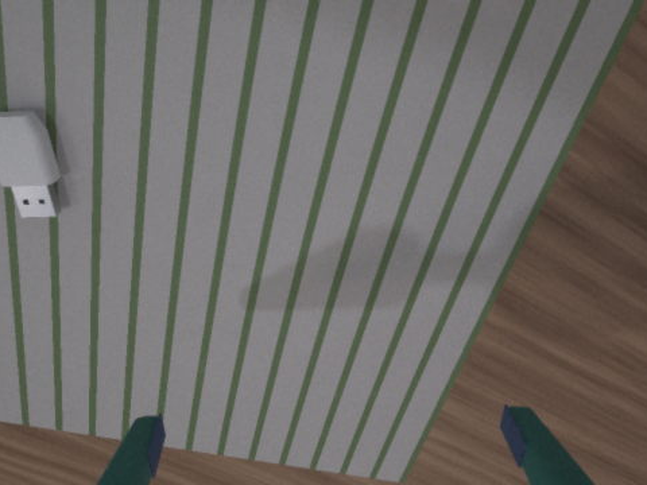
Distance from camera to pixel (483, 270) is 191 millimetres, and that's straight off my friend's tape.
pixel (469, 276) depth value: 192 millimetres
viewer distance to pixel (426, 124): 163 millimetres
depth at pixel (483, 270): 191 millimetres
